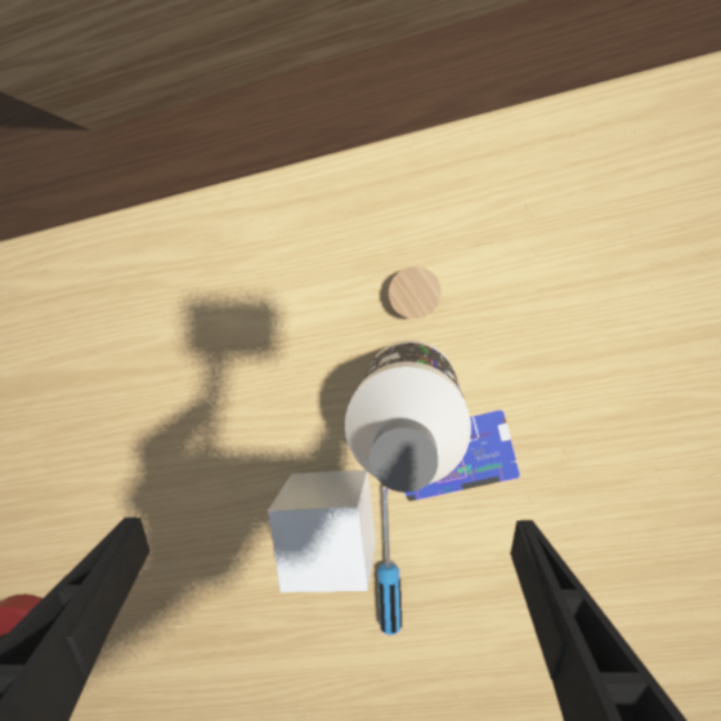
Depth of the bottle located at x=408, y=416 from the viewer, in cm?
22.2 cm
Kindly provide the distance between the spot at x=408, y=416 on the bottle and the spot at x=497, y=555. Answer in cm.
20.5 cm
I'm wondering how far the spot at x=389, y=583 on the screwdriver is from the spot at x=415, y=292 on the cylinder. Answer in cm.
21.9 cm
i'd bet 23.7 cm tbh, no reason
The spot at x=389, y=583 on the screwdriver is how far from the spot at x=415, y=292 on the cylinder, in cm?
21.9 cm
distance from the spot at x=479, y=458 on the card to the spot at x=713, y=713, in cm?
27.1 cm
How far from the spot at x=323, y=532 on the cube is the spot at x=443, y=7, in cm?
90 cm
